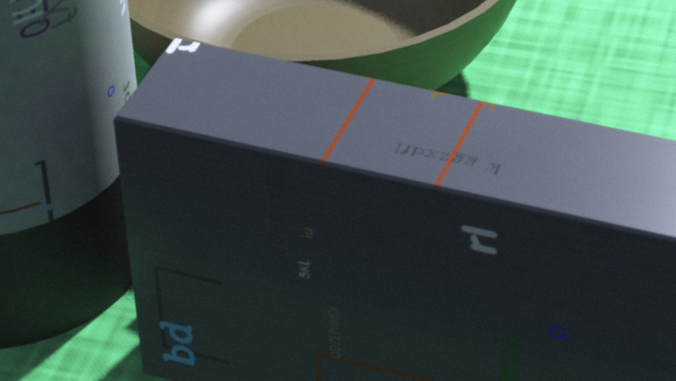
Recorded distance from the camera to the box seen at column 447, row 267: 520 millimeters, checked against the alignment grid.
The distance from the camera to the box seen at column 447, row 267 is 520 millimeters.
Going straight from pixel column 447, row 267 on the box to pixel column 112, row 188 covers 113 millimeters.
